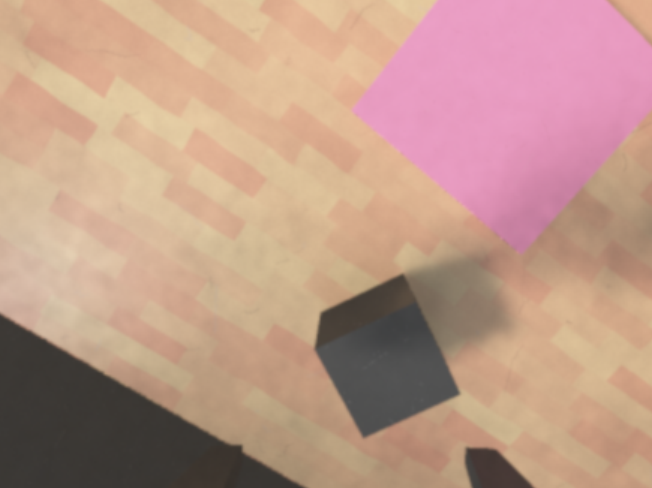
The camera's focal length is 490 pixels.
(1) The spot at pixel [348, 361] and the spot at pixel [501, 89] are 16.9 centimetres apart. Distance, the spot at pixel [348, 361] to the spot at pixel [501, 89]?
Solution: 16.9 centimetres
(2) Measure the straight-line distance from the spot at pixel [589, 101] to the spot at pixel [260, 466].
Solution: 92 centimetres
